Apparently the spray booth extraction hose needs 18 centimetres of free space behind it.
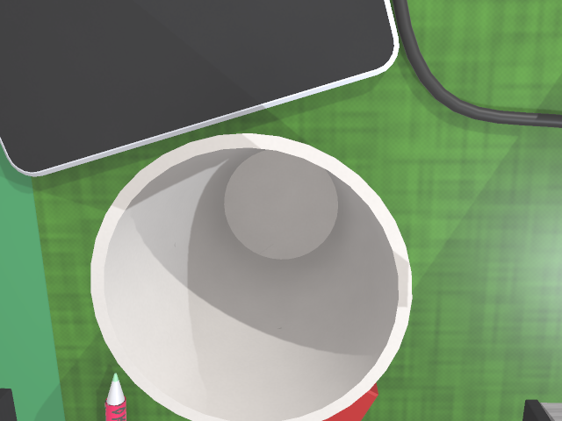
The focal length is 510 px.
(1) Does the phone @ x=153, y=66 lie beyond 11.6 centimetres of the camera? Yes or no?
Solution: Yes
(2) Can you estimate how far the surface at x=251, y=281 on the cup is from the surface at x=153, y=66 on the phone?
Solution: 8.5 centimetres
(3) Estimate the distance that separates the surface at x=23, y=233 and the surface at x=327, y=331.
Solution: 13.9 centimetres
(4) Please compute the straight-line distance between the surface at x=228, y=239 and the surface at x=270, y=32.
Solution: 7.7 centimetres
